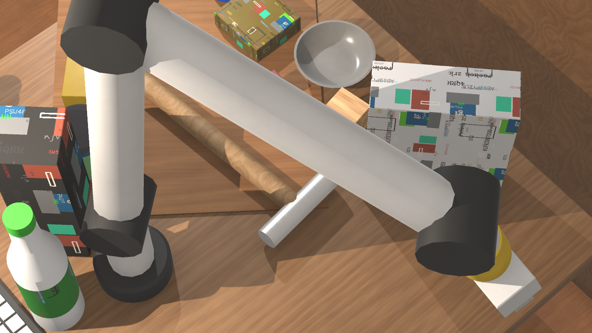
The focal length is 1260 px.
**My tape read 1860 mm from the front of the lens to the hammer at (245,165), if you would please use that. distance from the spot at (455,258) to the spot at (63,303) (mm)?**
The segment joining the spot at (455,258) and the spot at (63,303) has a length of 615 mm.

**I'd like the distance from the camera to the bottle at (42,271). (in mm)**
The distance between the lens and the bottle at (42,271) is 1612 mm.

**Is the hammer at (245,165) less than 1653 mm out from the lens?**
no

